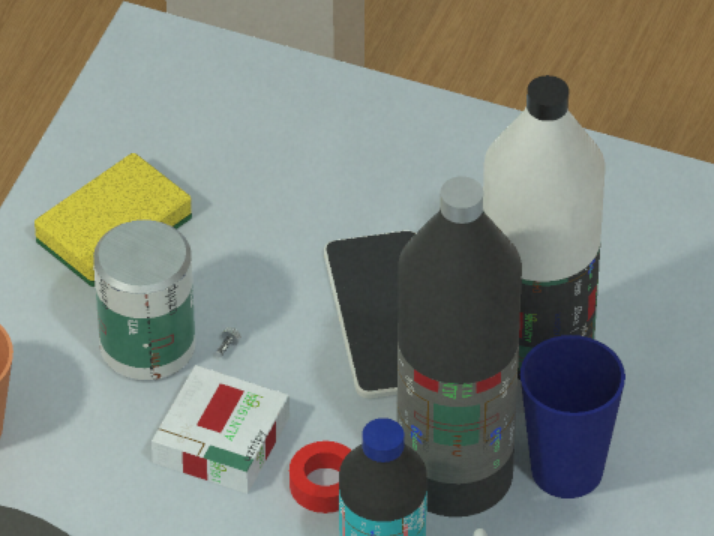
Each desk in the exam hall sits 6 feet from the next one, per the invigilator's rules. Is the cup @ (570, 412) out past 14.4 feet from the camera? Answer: No
